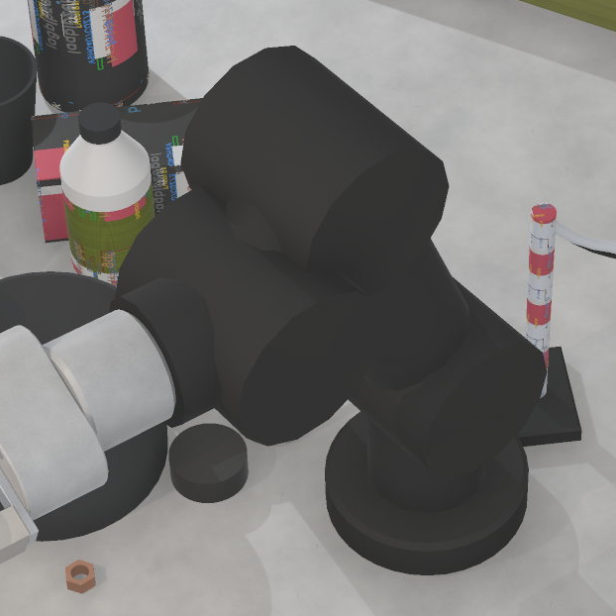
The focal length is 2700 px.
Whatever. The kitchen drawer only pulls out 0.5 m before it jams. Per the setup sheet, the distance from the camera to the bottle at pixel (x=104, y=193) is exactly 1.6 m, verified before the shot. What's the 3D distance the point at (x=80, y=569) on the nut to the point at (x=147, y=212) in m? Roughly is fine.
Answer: roughly 0.2 m
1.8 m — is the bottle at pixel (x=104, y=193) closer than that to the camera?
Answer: yes
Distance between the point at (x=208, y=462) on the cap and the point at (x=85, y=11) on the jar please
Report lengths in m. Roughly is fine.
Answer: roughly 0.3 m
